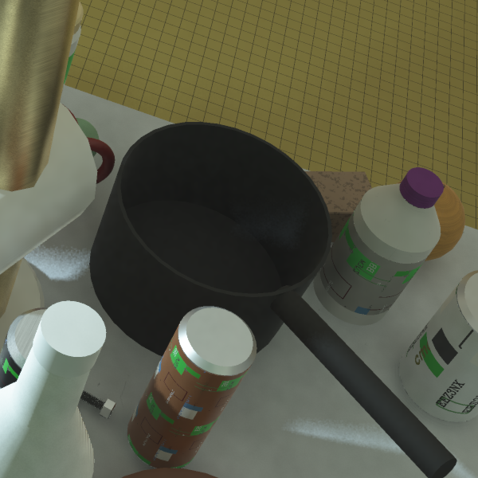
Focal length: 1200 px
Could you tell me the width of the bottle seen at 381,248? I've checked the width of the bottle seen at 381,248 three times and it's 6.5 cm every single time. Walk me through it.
Actual size = 6.5 cm (as stated)
Answer: 6.5 cm
